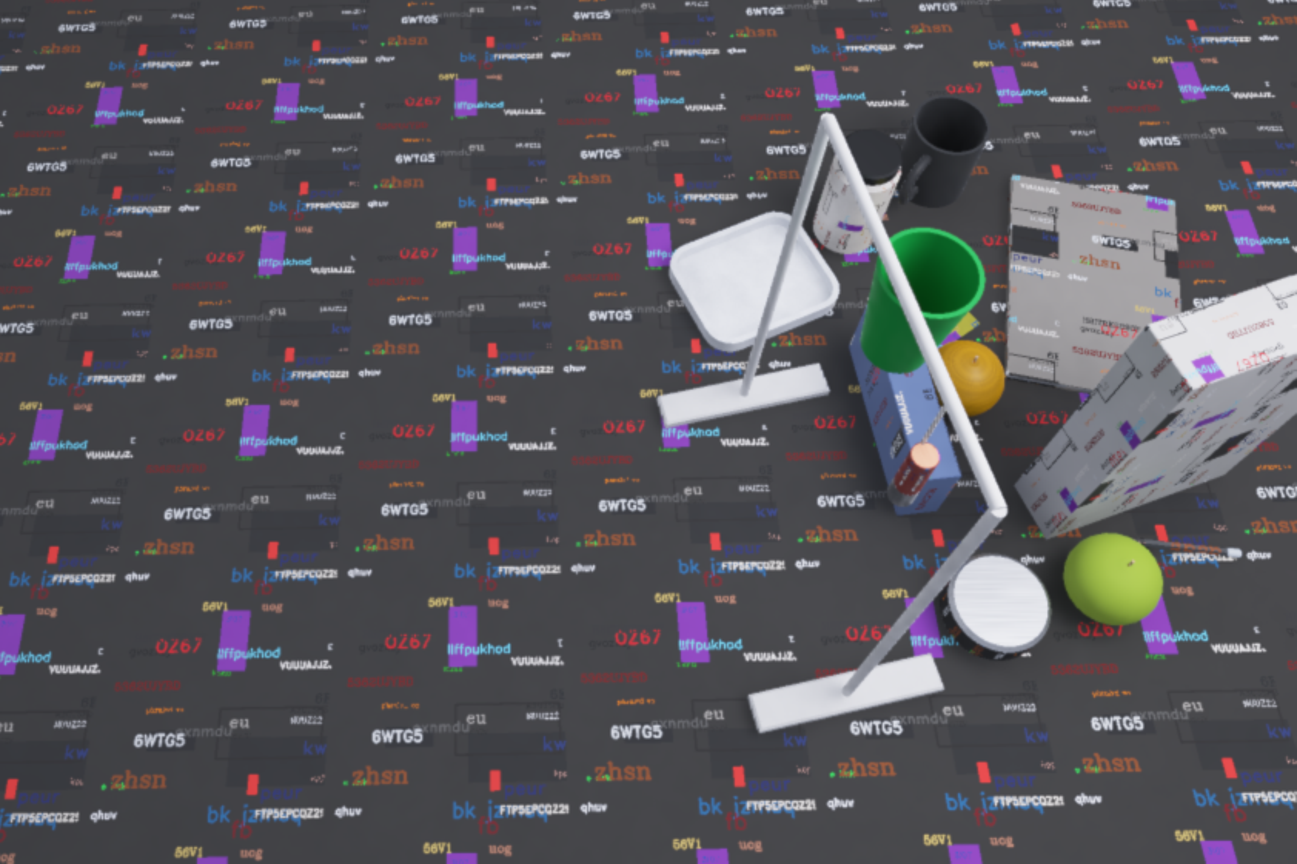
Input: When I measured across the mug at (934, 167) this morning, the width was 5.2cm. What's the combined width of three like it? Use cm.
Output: That would be 15.6cm.
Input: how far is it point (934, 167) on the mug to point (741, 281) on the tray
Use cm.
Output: 16.6cm
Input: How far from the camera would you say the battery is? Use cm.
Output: Depth: 60.8cm.
